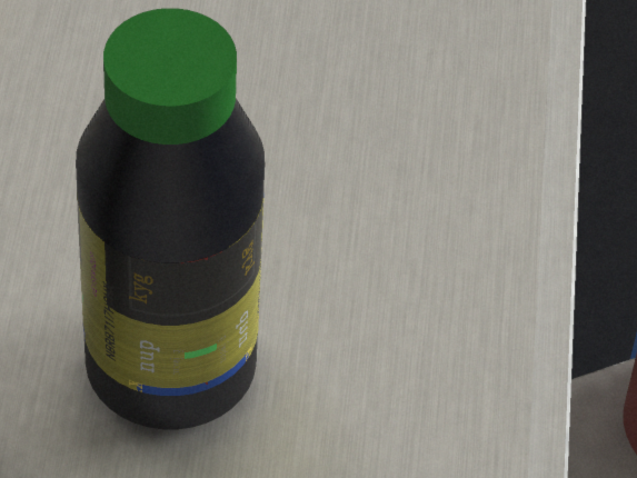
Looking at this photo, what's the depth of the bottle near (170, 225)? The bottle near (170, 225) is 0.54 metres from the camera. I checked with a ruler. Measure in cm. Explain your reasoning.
Depth = 54.0 cm (from the question)
There's nothing to calculate: the depth is 54.0 cm.
